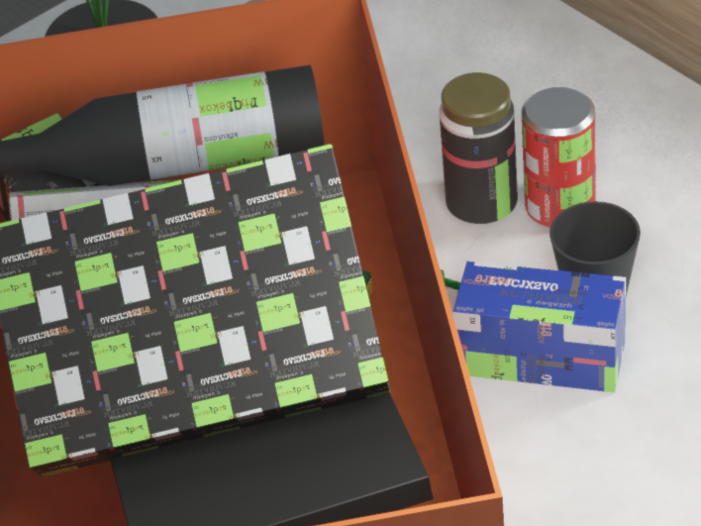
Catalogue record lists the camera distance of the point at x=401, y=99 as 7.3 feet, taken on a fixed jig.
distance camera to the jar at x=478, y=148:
6.6 feet
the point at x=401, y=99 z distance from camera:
7.3 feet
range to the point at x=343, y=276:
5.7 feet
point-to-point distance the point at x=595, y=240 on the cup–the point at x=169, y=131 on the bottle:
1.3 feet
